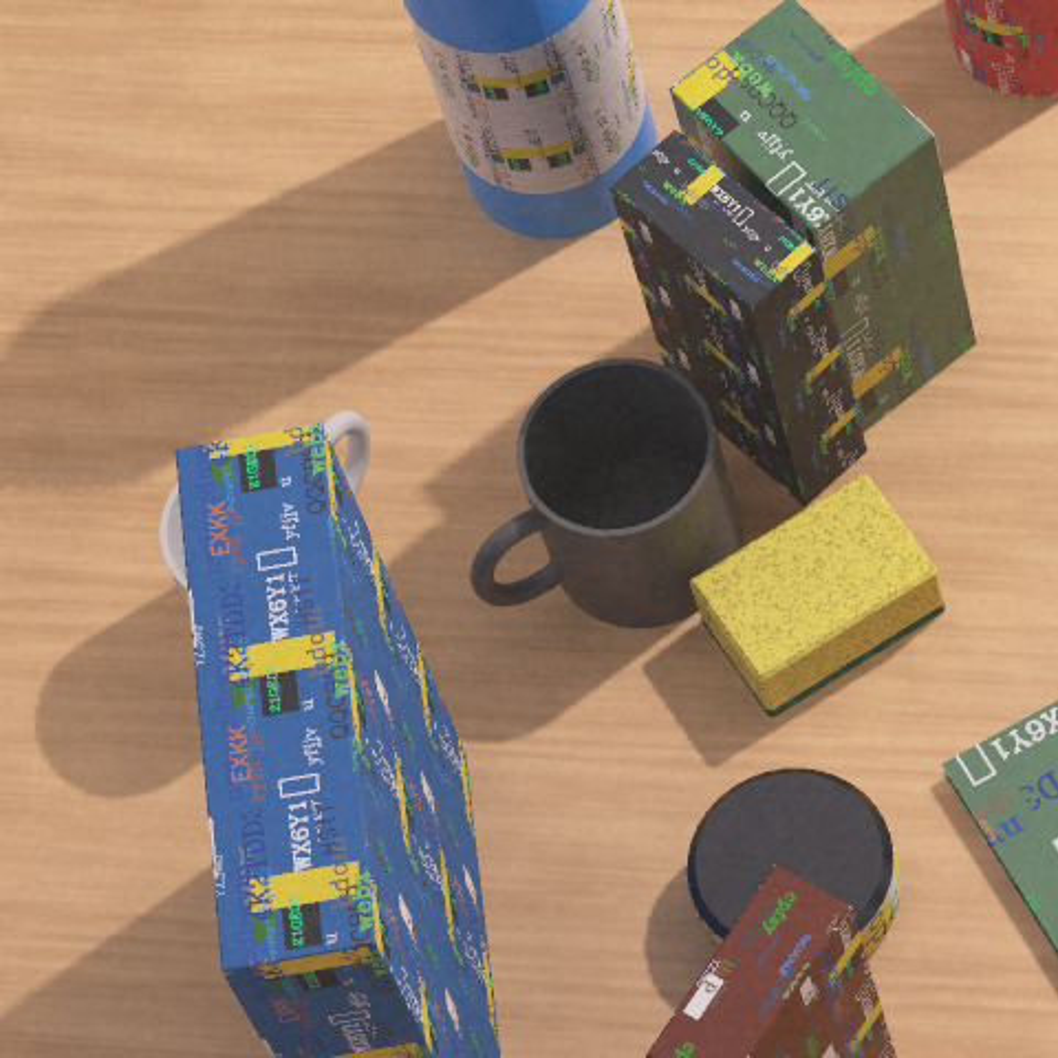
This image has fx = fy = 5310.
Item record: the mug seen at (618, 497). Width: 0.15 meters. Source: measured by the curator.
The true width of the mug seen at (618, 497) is 0.15 meters.
